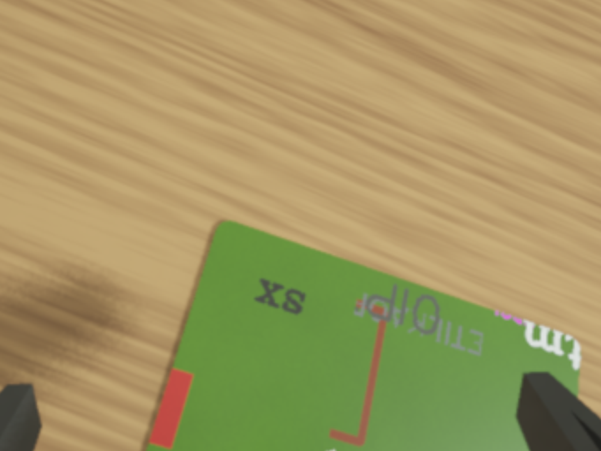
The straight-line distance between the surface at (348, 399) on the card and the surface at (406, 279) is 3cm.
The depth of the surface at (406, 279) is 14.4cm.
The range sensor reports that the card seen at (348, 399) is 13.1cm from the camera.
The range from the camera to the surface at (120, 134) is 13.5cm.
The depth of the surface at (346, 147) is 15cm.
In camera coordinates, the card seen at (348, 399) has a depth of 13.1cm.
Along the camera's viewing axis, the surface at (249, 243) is 13.5cm out.
